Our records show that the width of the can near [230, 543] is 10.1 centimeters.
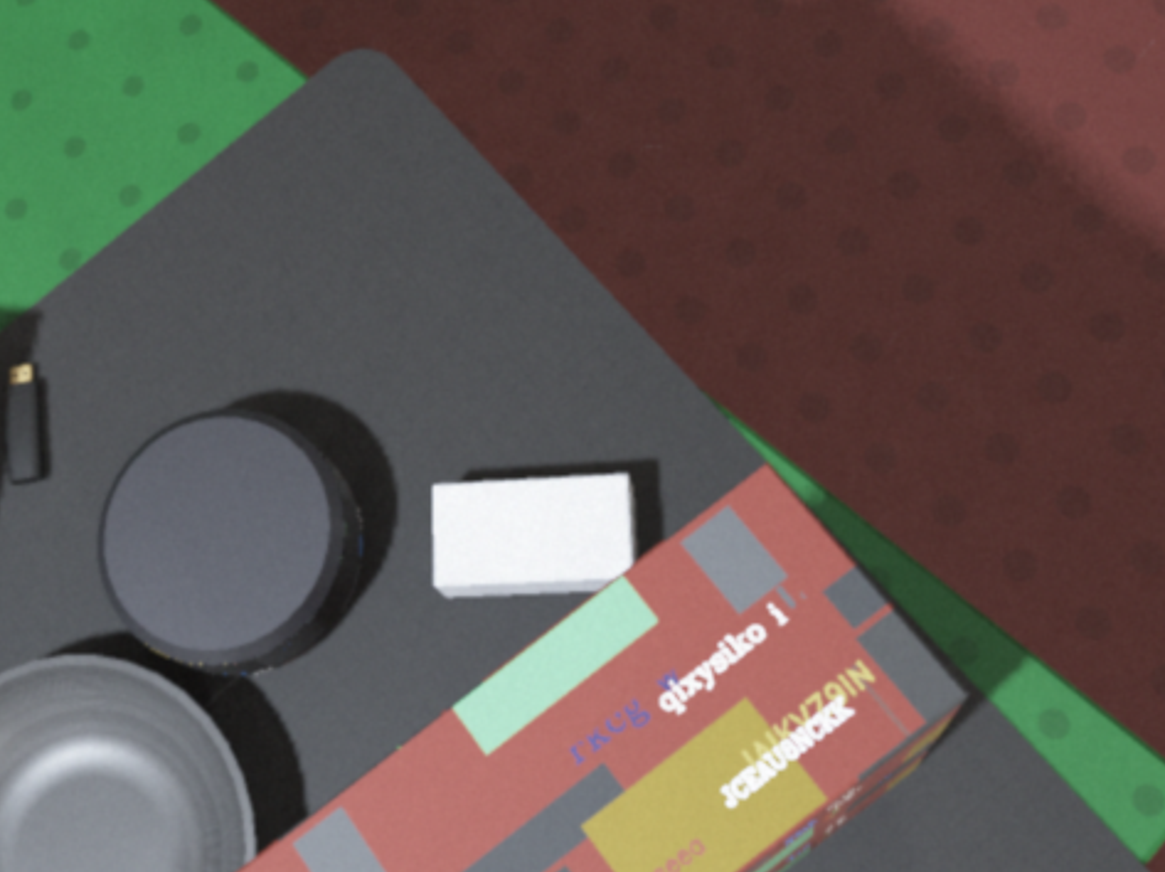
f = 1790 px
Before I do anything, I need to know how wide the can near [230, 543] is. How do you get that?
Actual size = 10.1 cm (your figure)
There's nothing to calculate: the width is 10.1 cm.
